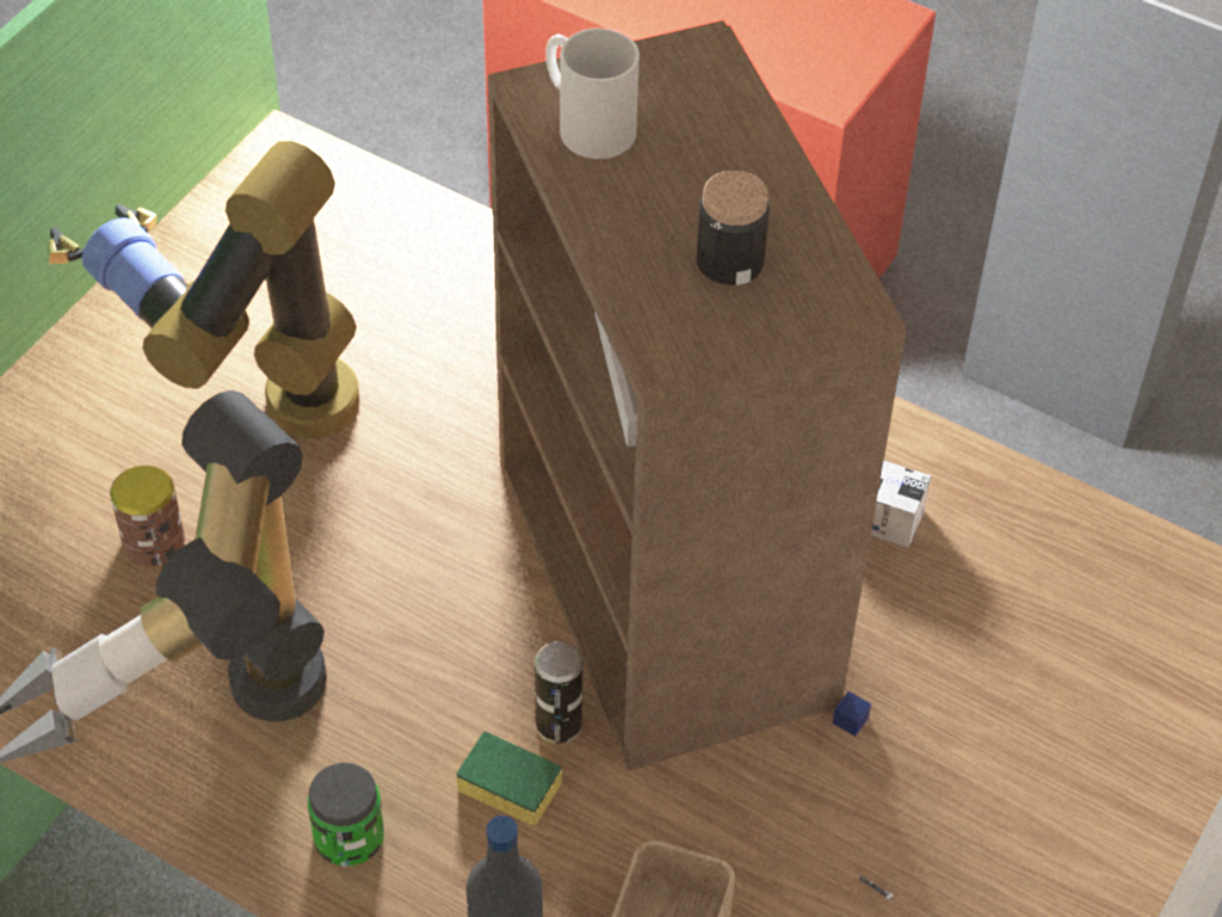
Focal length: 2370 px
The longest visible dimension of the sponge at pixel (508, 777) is 10 cm.
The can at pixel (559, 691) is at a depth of 257 cm.
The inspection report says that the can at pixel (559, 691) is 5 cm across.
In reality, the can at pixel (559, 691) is 5 cm wide.
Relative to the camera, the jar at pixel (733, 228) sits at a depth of 213 cm.
